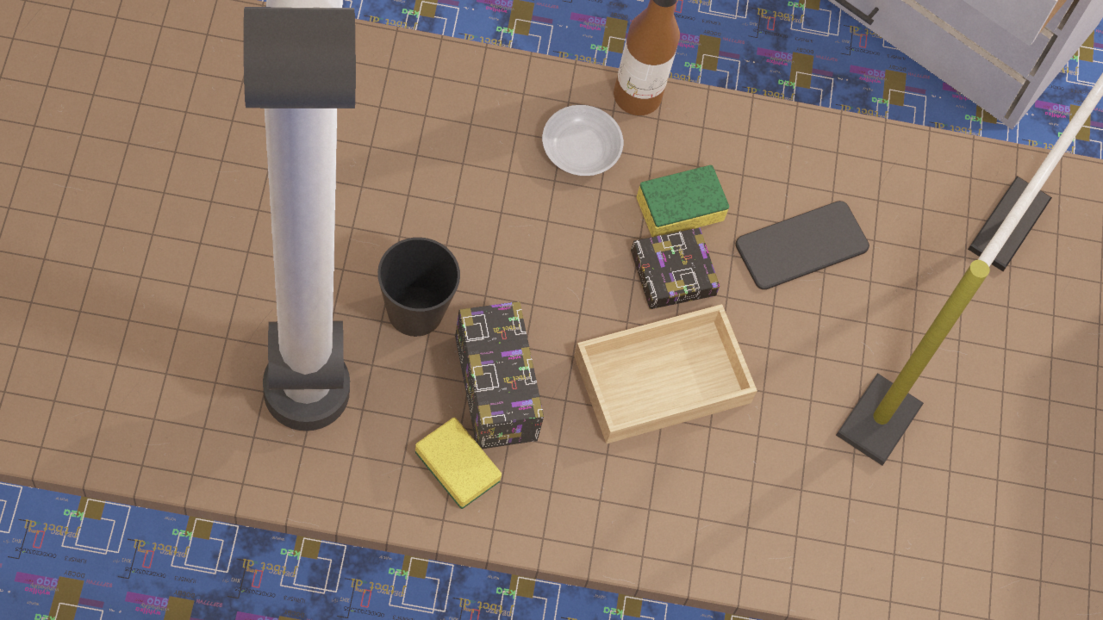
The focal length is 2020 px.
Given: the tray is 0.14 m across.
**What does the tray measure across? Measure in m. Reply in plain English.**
That's given as 0.14 m.

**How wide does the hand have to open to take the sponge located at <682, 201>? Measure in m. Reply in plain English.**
0.08 m

